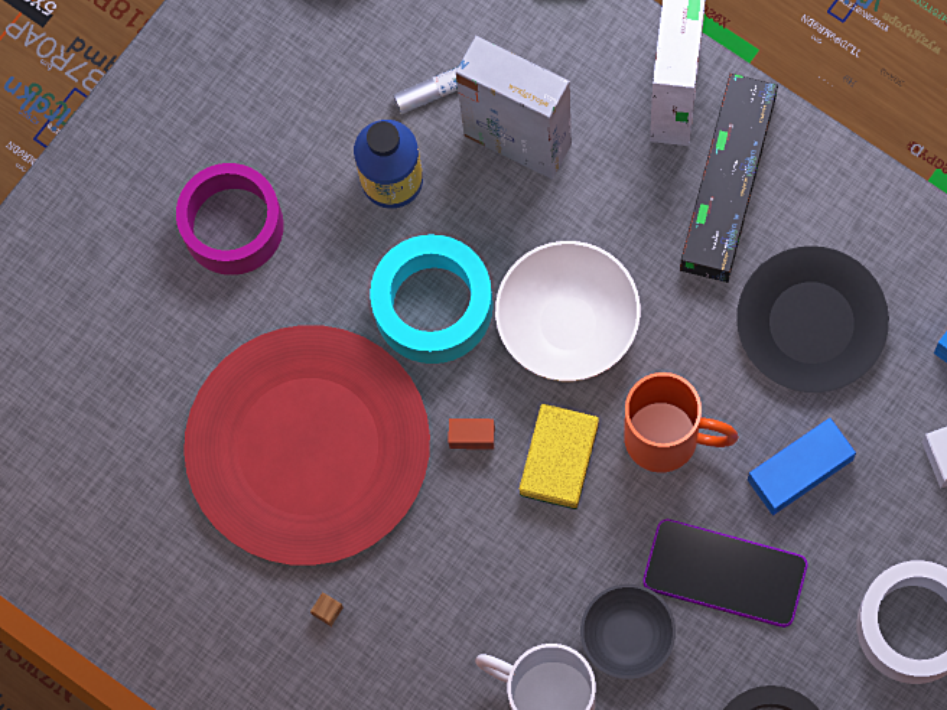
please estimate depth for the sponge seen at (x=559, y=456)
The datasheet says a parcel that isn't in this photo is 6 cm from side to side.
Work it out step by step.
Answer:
Actual span ≈ 5.5 cm
Edges: (530, 449), (588, 464)
Span in pixels = √((588 - 530)² + (464 - 449)²) = 60 px
Focal length ≈ 2930 px
Depth = focal length × actual span / span in pixels = 2930 × 5.5 / 60 = 268.6 cm
